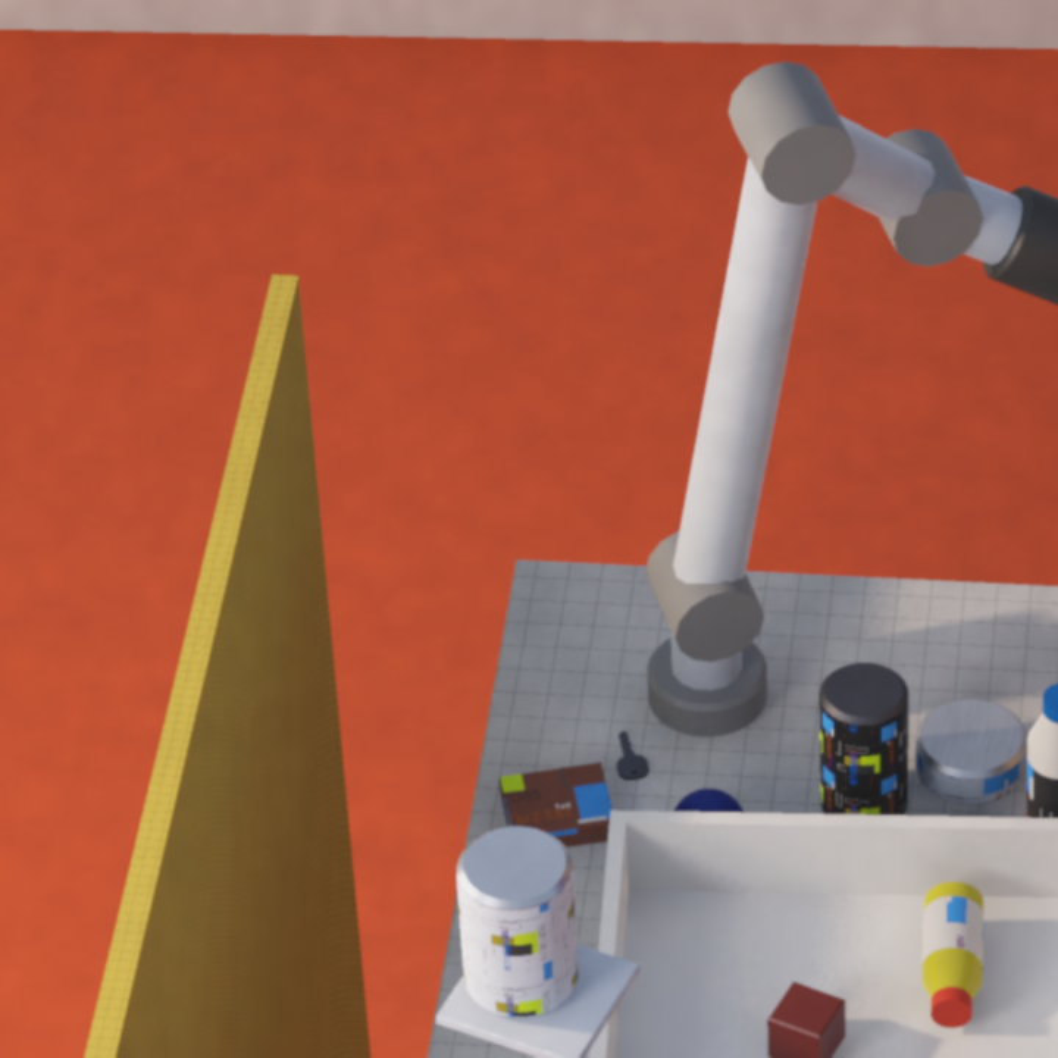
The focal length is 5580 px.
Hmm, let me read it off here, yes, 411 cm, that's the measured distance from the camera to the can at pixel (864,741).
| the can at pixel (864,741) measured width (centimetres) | 6 |
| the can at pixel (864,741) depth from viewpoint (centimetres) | 411 |
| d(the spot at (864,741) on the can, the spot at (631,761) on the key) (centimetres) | 22 |
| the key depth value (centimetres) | 423 |
